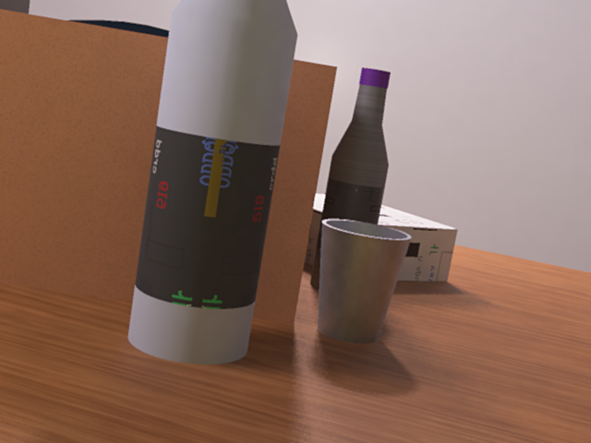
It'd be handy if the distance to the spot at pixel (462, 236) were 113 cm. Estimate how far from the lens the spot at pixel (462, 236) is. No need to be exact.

419 cm

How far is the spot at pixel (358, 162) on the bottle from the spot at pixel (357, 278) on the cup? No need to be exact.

18 cm

